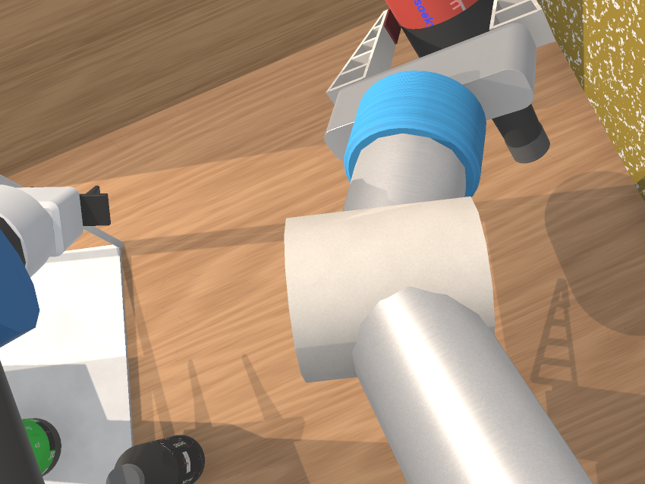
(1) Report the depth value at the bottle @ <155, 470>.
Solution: 62.9 cm
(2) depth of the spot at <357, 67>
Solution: 42.7 cm
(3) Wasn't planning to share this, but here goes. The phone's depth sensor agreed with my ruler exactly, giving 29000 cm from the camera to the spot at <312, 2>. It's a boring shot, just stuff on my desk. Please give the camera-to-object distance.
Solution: I think there's been a mix-up: it looks like 93.8 cm, not 29000 cm.
